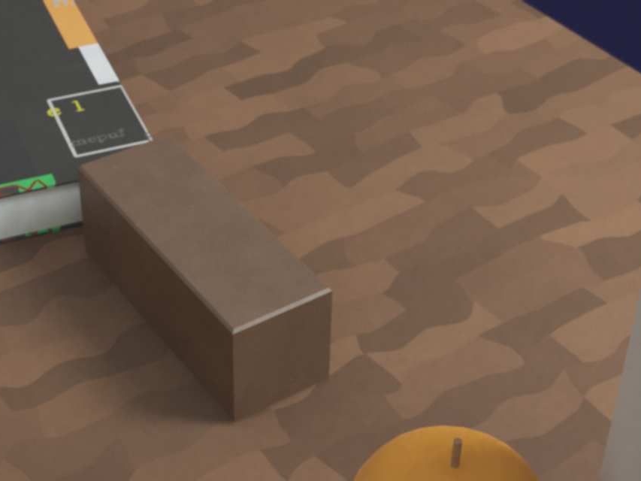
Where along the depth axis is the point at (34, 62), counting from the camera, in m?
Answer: 0.633 m
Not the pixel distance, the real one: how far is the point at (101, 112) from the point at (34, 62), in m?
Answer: 0.052 m
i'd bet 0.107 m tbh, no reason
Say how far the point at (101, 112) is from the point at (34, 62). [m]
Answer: 0.052 m
